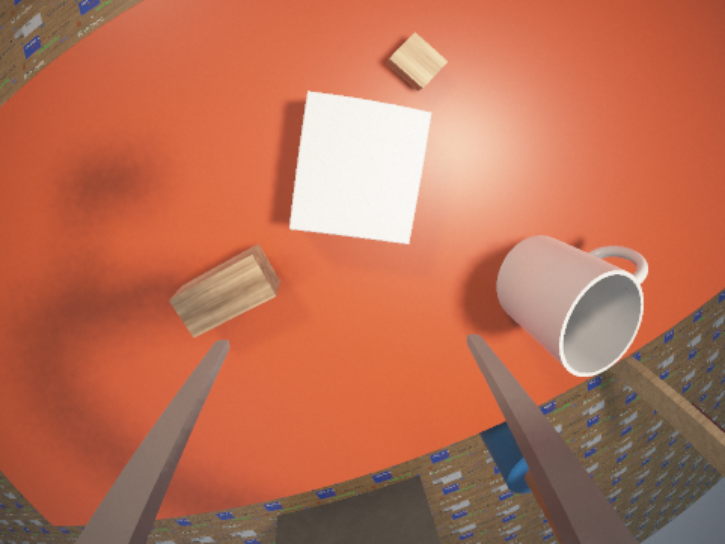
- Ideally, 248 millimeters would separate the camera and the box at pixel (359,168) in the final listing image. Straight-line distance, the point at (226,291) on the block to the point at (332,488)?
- 1665 millimeters
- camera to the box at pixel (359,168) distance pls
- 238 millimeters
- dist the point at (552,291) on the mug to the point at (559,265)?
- 23 millimeters
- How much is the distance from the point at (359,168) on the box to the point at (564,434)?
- 2020 millimeters
